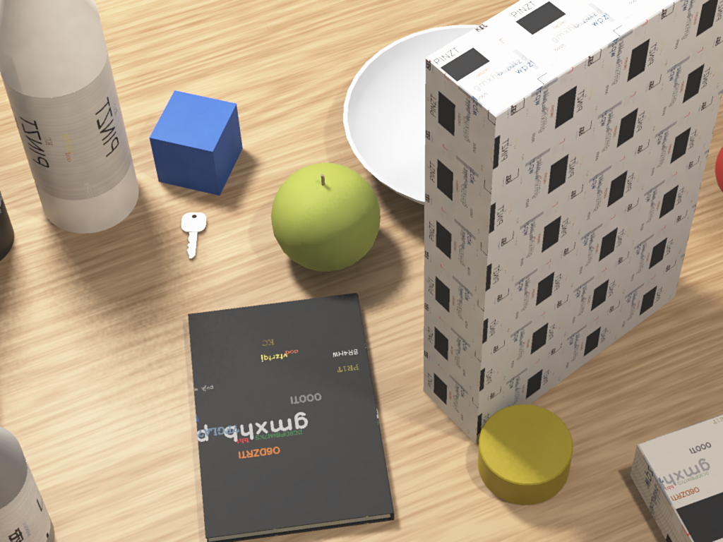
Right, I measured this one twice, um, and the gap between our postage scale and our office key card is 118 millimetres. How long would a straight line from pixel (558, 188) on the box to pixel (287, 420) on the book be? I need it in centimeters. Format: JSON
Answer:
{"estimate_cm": 28}
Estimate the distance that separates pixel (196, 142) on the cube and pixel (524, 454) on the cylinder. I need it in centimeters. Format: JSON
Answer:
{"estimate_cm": 35}
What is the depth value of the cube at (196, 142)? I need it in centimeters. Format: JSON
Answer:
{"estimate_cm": 113.6}
